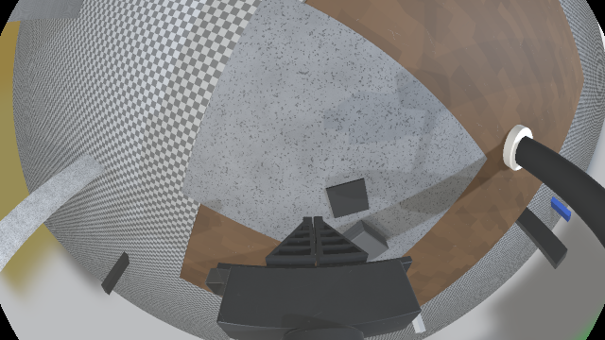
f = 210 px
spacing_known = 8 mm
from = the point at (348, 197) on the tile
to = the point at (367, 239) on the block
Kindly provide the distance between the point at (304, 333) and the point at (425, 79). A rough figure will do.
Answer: 29 centimeters
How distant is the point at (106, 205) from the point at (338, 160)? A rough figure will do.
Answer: 213 centimeters
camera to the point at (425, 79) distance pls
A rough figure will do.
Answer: 22 centimeters
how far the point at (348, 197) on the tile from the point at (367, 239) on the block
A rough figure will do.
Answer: I think there's been a mix-up: it looks like 8 centimeters, not 8 mm.
